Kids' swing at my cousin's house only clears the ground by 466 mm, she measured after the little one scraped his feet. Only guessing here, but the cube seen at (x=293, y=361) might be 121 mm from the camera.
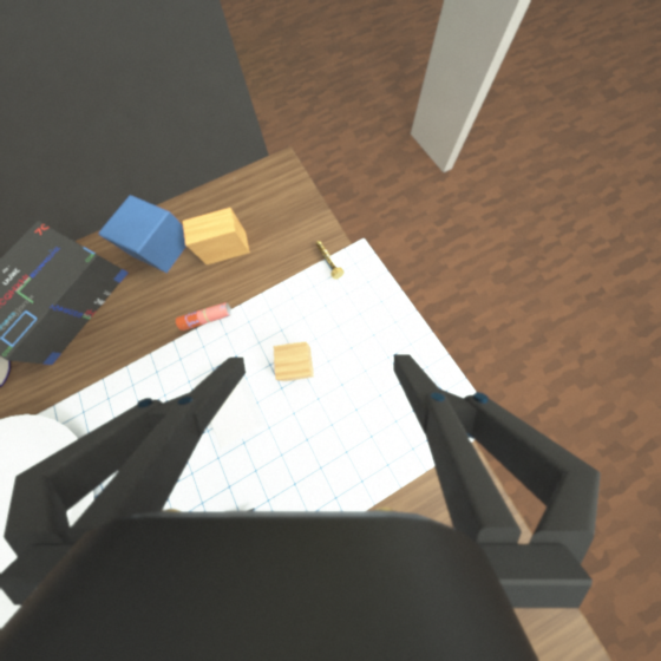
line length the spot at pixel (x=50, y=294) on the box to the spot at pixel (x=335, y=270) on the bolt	270 mm.
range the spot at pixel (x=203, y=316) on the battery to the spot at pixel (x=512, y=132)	1982 mm.
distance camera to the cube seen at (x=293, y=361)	196 mm.
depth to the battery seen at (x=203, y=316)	228 mm.
